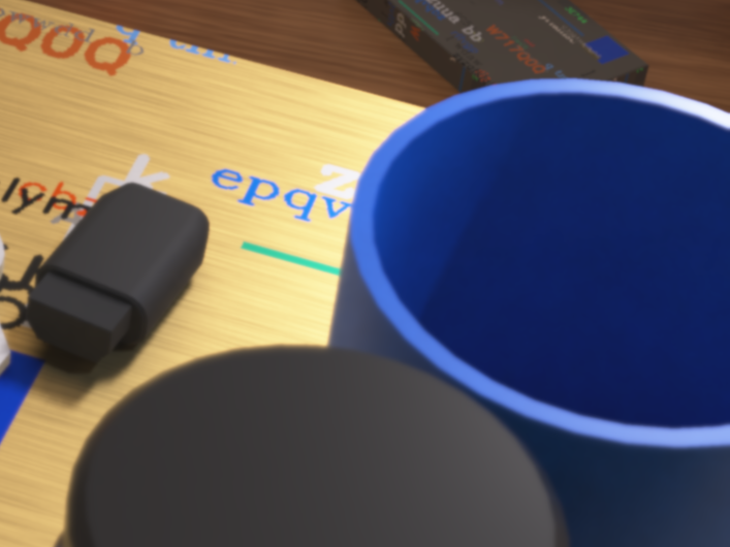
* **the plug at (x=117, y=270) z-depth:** 0.467 meters
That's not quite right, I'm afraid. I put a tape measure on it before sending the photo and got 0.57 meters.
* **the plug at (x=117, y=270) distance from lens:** 0.57 meters
